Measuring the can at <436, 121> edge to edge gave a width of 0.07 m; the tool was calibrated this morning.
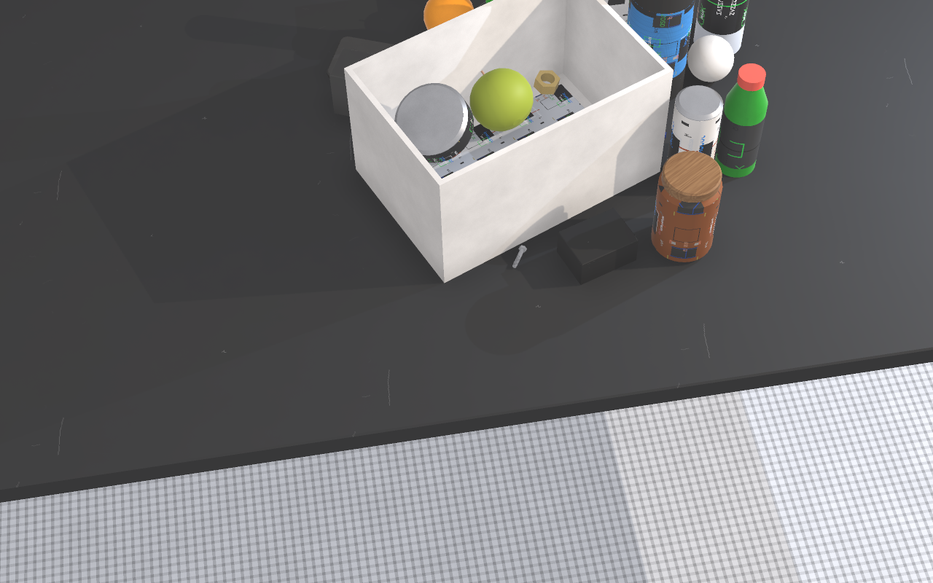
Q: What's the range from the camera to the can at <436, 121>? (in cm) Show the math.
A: Actual span = 7.0 cm, as given
Opposite edges: (411, 141), (463, 99)
Apparent span = sqrt((463 - 411)^2 + (141 - 99)^2) = 67 px
Focal length: about 1500 px
Distance = focal length * actual span / apparent span = 1500 * 7.0 / 67 = 156.7 cm
